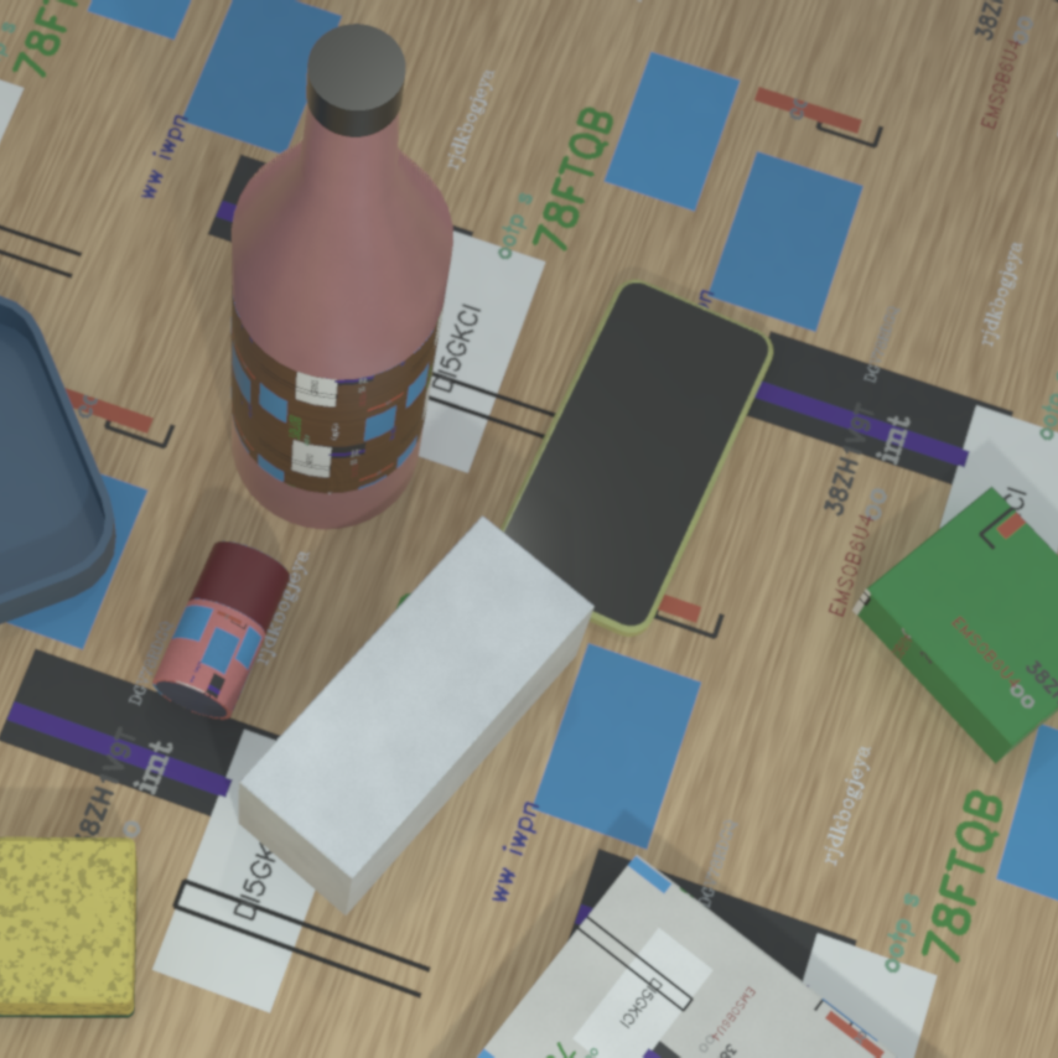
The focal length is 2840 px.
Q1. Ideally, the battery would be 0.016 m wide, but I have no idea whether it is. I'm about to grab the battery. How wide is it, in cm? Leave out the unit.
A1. 3.2

